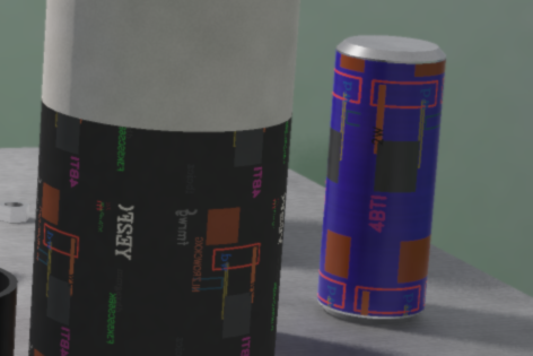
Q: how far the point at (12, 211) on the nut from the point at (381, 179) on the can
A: Roughly 251 mm.
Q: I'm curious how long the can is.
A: Roughly 139 mm.
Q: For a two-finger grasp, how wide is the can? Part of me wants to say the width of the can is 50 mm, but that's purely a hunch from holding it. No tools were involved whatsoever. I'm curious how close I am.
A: Roughly 53 mm.
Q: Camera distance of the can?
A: Roughly 1074 mm.
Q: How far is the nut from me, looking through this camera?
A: Roughly 1239 mm.
